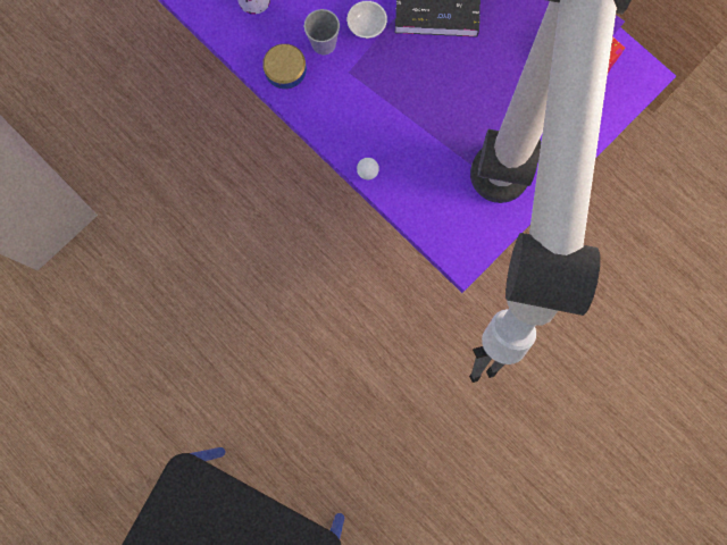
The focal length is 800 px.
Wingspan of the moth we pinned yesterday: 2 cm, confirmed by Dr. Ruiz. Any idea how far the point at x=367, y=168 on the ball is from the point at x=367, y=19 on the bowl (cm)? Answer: 33 cm
